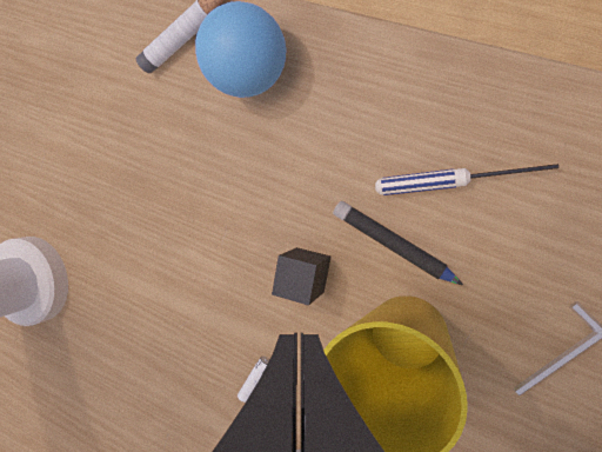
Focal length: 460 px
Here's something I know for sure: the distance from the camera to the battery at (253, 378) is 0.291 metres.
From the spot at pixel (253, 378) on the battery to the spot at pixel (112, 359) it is 0.118 metres.
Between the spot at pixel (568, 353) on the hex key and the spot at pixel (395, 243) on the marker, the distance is 0.102 metres.
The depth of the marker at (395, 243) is 0.251 metres.
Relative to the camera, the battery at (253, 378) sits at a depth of 0.291 metres.
